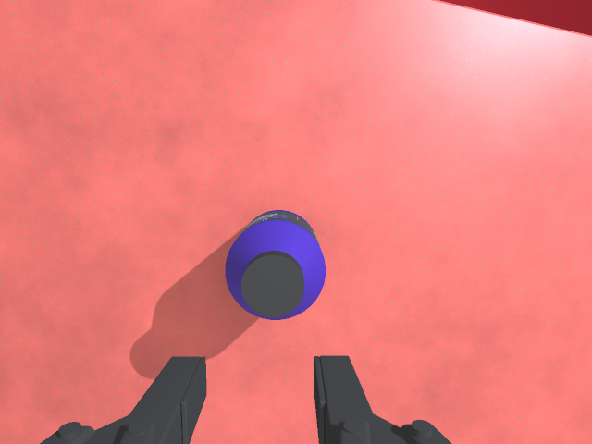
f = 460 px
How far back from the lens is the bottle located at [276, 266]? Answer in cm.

21.5

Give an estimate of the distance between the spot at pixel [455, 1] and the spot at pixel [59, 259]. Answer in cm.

110.3

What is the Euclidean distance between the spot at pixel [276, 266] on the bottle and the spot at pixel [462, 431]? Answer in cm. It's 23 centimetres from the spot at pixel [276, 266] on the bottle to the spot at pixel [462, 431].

23

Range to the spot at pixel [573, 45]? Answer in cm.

31.5

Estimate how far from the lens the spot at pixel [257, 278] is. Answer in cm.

21.6

